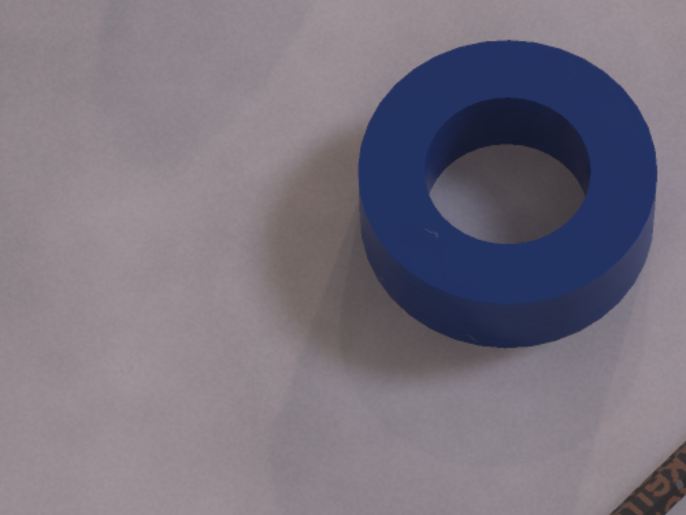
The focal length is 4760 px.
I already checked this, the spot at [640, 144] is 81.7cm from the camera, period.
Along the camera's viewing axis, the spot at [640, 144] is 81.7cm out.
